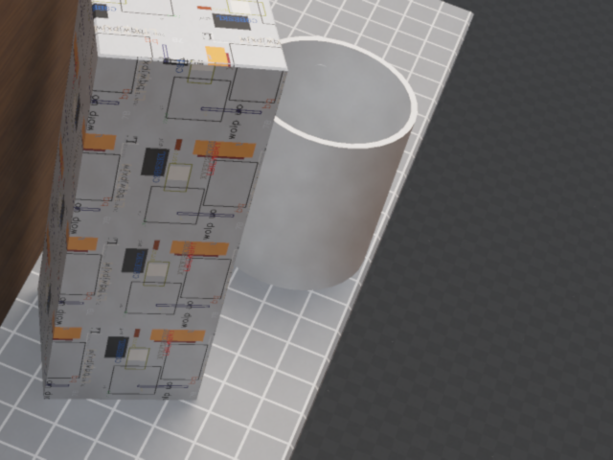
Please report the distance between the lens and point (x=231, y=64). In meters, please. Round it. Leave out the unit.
0.5
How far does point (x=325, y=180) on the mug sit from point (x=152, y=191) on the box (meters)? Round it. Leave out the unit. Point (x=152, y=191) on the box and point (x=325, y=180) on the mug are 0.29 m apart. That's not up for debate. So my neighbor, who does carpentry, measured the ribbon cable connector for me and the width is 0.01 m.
0.29
